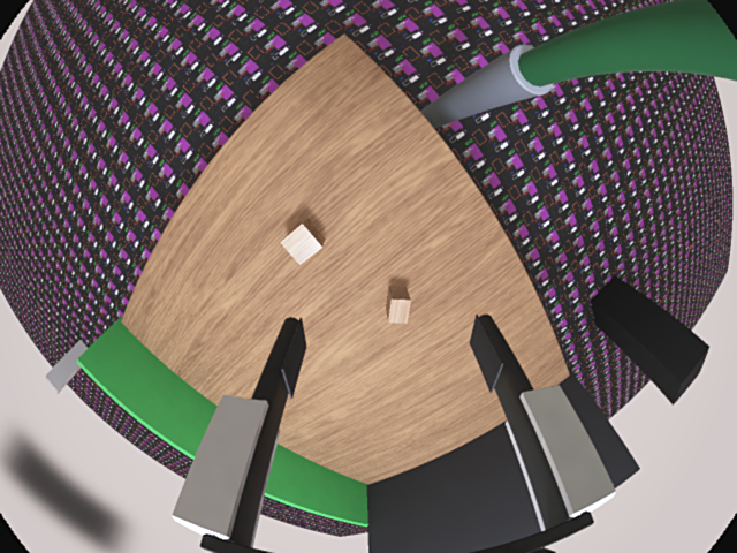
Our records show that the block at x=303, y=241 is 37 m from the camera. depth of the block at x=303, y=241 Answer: 37 m can't be right. It looks like about 37 cm.
